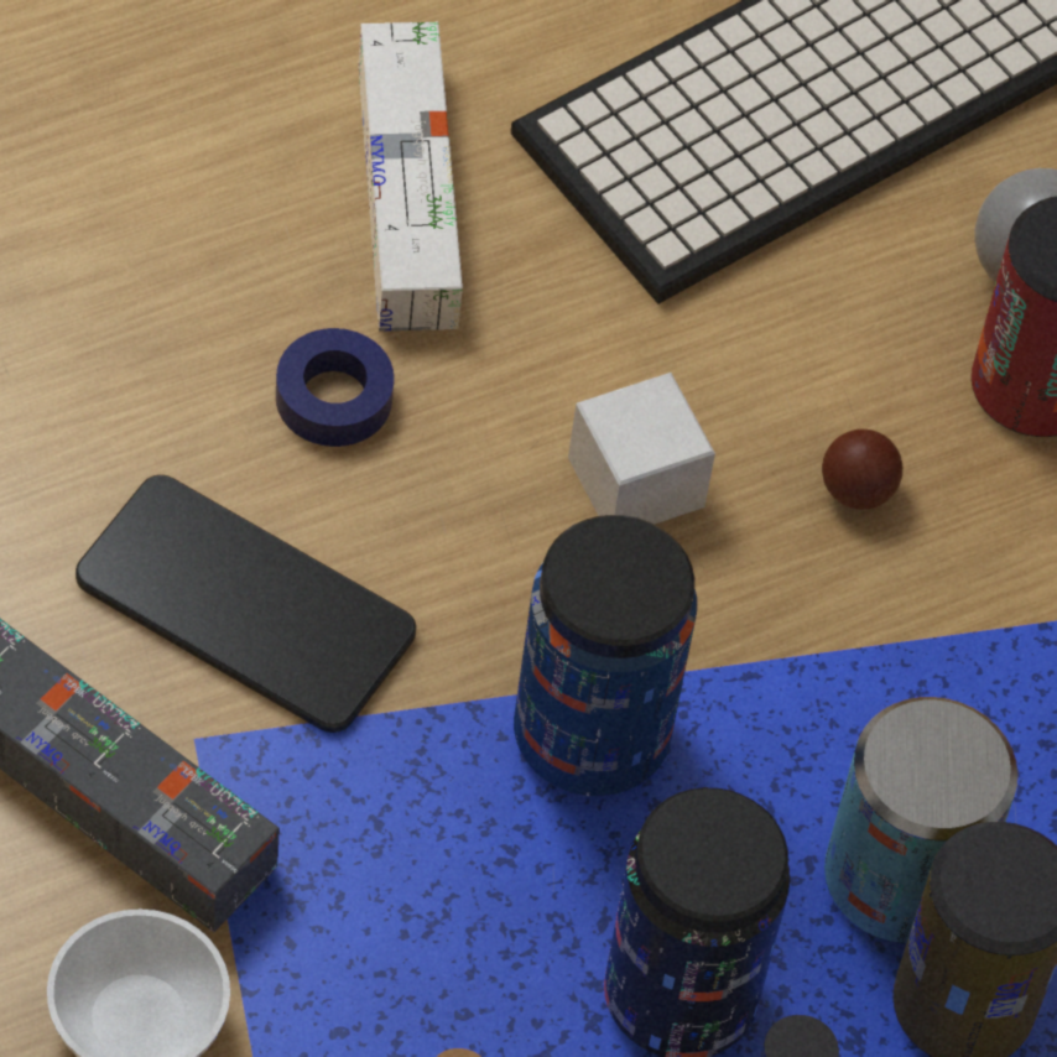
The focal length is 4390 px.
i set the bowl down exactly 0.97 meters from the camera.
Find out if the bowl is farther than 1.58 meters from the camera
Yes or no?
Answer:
no
